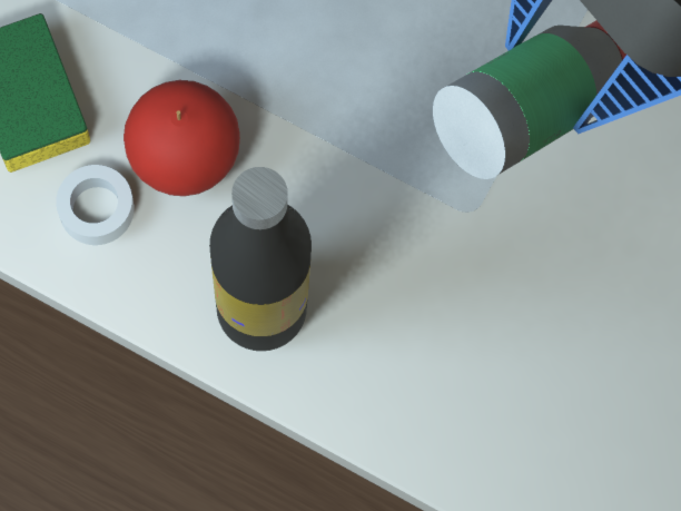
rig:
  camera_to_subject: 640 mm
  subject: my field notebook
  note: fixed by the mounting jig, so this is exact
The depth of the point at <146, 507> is 1819 mm.
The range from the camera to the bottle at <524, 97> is 733 mm.
